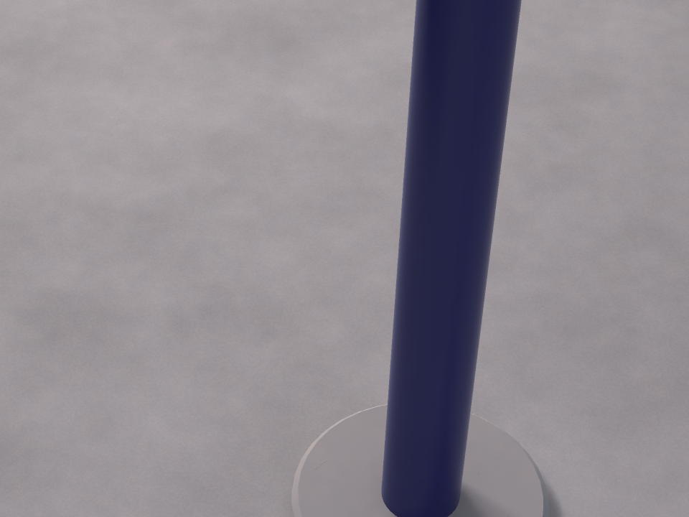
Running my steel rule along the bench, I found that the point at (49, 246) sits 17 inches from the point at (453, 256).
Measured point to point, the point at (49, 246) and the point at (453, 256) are 17 inches apart.
